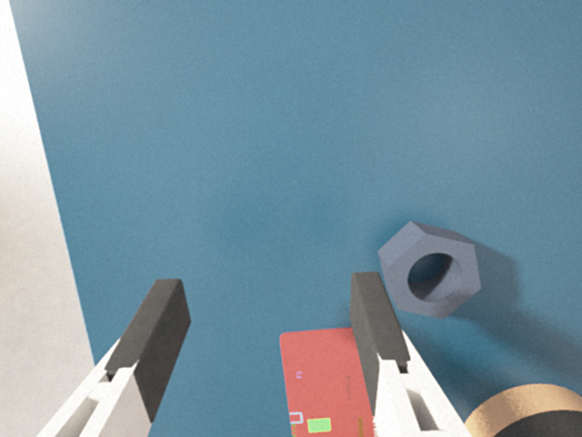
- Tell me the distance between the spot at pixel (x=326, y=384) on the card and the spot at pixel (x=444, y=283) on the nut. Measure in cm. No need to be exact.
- 7cm
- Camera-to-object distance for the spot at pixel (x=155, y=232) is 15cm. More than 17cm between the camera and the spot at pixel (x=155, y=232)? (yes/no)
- no
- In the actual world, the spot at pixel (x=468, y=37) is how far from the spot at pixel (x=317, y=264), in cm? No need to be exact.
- 11cm
